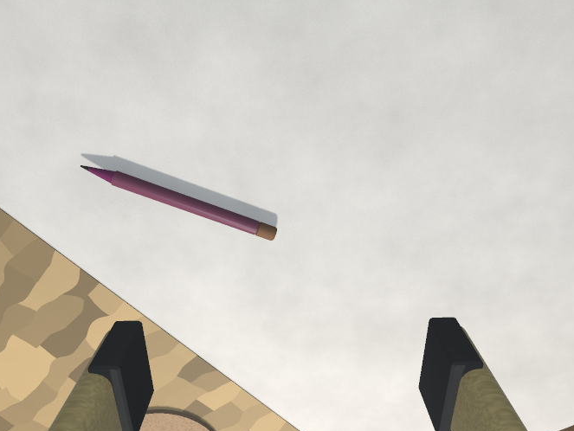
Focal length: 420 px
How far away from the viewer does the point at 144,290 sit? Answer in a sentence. The depth is 11.9 in.
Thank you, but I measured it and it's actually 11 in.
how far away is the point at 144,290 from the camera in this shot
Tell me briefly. 11 in from the camera.
